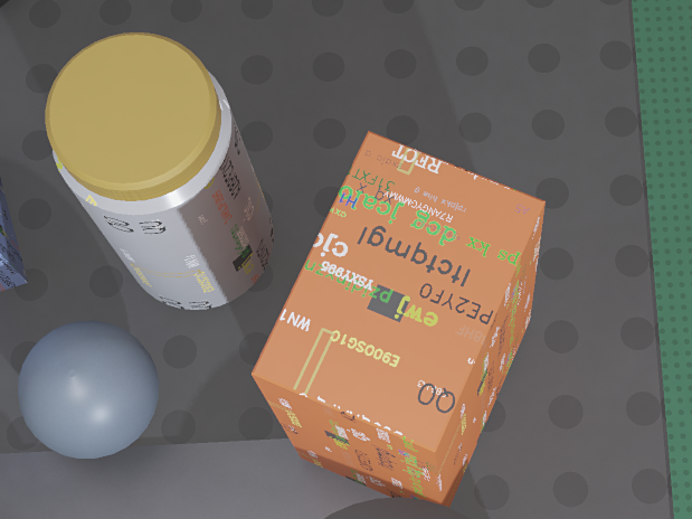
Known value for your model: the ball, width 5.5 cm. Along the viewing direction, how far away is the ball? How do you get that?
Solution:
Actual size = 5.5 cm (as stated)
Edge pixels: (18, 389), (158, 389)
Size in the image = 158 - 18 = 140 px
Focal length: about 1540 px
Distance = focal length * actual size / size in the image = 1540 * 5.5 / 140 = 60.5 cm
